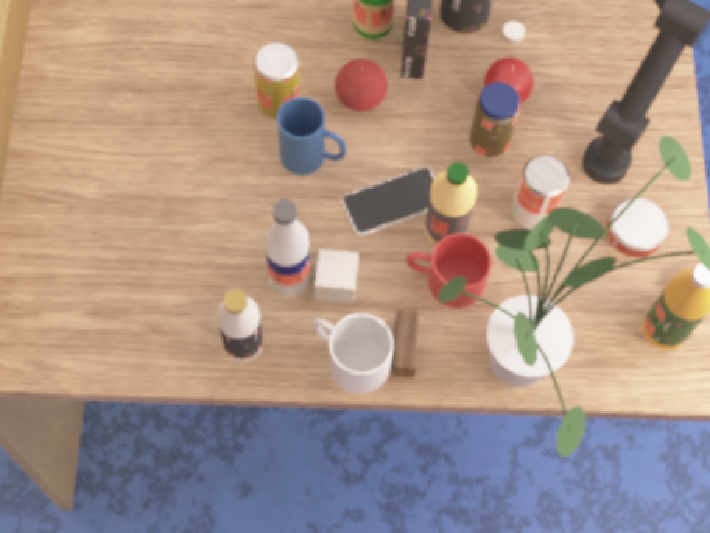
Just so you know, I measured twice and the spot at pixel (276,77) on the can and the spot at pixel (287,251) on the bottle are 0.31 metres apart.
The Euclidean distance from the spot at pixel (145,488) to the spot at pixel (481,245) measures 1.1 metres.
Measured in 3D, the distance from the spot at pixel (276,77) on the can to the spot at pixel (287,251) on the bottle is 0.31 metres.
